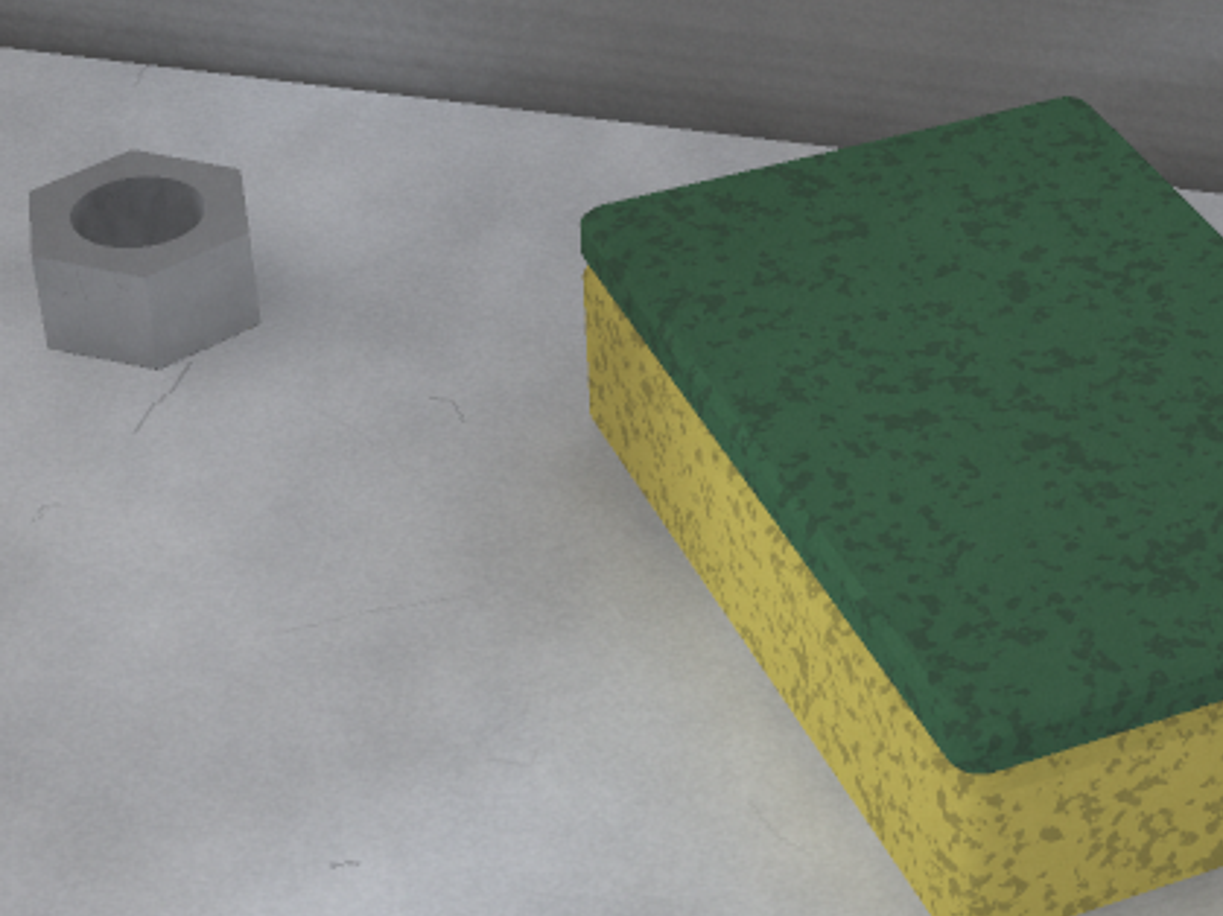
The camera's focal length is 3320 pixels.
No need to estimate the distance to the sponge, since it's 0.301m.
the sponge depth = 0.301m
